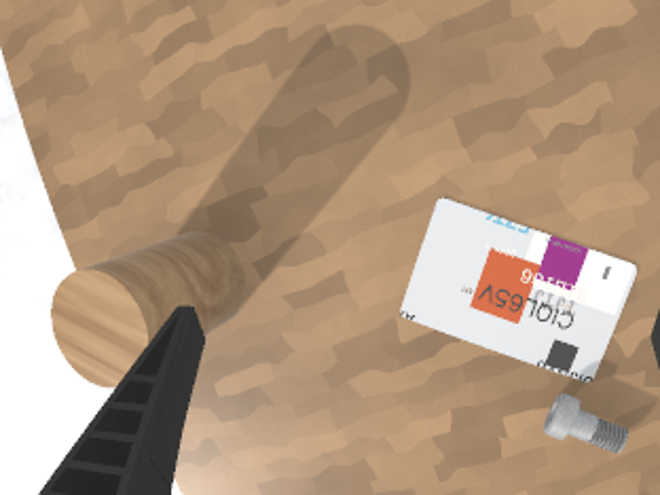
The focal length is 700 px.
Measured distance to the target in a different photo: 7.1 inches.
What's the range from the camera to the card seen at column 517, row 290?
10.9 inches
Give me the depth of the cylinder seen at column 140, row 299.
9.5 inches
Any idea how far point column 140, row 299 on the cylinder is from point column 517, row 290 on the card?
5.7 inches
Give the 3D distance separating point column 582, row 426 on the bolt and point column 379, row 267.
4.2 inches
